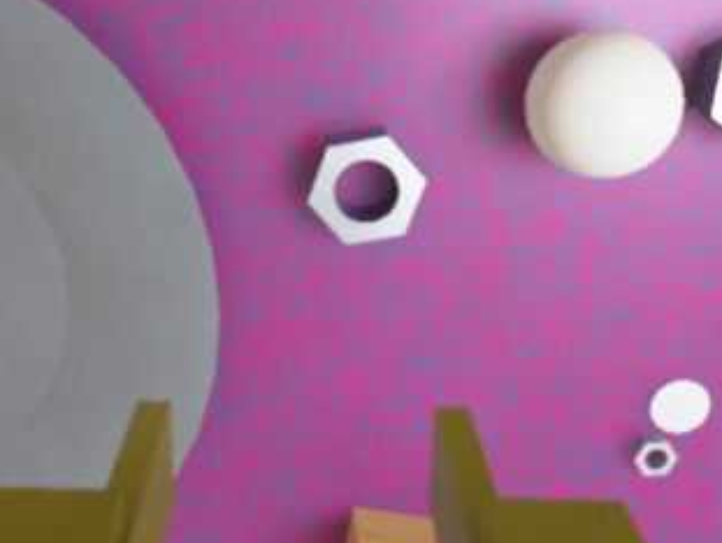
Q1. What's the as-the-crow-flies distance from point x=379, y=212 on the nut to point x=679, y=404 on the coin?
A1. 5 in

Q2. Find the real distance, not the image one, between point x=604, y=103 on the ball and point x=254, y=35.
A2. 4 in

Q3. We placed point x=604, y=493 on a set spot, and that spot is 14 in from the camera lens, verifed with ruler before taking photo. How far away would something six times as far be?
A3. 84 in

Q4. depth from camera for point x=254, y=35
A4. 11 in

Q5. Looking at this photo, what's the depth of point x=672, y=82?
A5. 10 in

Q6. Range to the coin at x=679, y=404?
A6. 13 in

